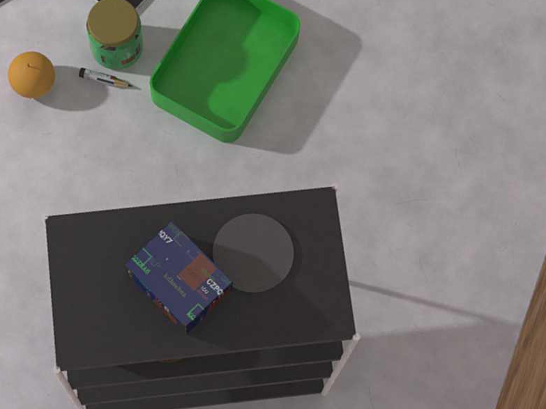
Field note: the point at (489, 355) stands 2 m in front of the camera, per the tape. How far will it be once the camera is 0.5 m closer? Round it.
It works out to 1.5 m.
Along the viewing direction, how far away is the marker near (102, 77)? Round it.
It's 2.1 m away.
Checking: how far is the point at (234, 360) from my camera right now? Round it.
It's 1.7 m away.
